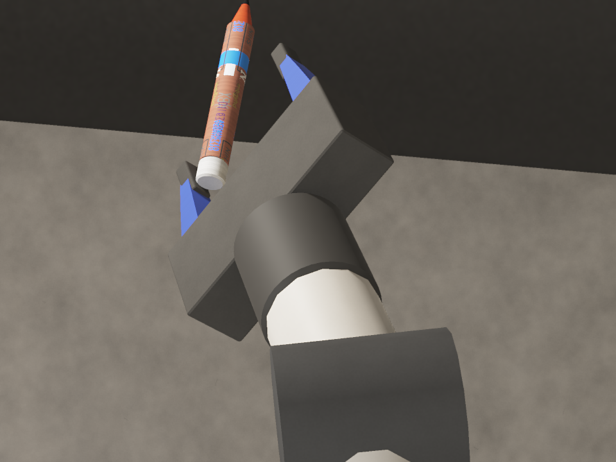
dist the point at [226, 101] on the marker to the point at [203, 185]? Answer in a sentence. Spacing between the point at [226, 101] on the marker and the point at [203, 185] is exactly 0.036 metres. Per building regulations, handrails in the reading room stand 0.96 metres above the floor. I get 0.036 metres.
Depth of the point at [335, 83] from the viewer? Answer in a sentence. That's 1.277 metres.
